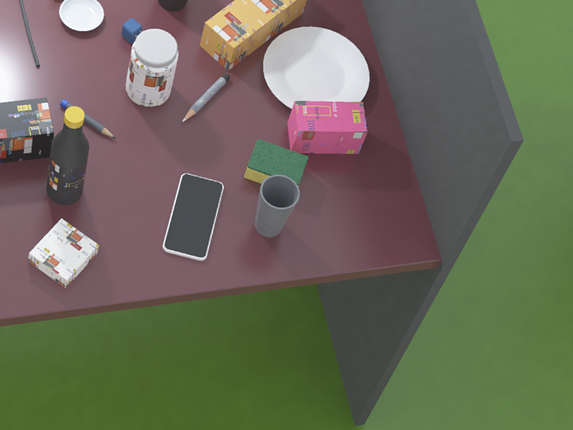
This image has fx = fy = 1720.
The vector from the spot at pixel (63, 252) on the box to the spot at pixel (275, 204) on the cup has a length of 1.2 ft.
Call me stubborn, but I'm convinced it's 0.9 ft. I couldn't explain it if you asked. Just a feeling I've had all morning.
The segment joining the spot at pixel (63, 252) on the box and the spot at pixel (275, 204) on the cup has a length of 1.2 ft.
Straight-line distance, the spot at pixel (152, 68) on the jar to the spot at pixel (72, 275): 1.2 ft.
